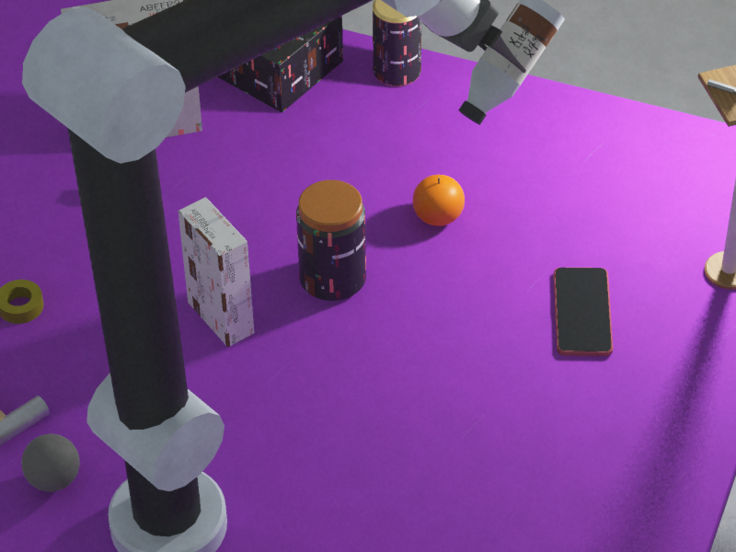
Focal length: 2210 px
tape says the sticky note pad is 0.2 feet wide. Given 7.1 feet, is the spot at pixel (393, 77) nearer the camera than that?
no
